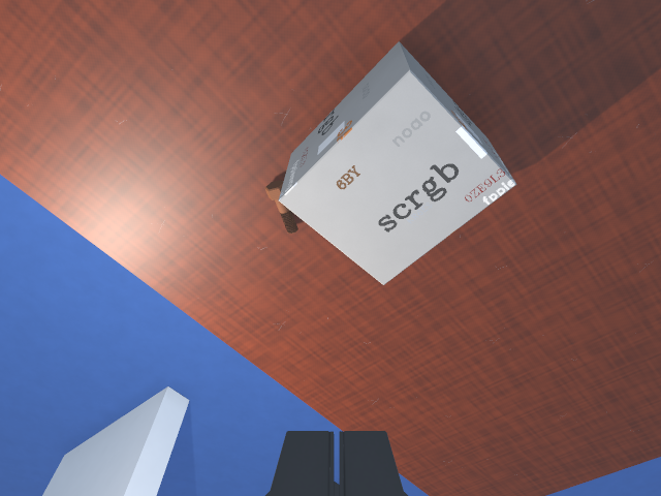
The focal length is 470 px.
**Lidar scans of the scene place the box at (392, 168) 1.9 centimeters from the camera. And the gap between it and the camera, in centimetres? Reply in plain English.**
It looks closer to 29.1 centimeters, so I'd double-check that 1.9 centimeters.

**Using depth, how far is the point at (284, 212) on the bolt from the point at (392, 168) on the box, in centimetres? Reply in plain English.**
The distance is about 12.6 centimeters.

